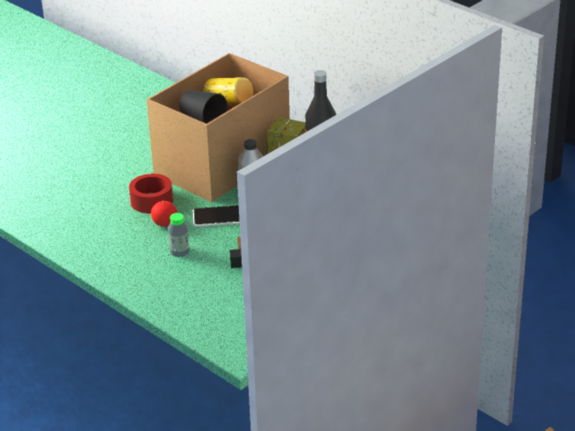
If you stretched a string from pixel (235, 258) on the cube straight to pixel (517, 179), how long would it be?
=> About 0.8 meters.
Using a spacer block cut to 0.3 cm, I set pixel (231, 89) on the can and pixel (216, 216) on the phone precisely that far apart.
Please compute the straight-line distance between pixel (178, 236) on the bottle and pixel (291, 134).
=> About 0.4 meters.
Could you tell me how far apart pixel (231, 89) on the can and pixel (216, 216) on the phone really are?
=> That 0.3 cm doesn't fit this picture. I'd estimate 0.3 meters.
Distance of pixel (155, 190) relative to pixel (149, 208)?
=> About 0.1 meters.
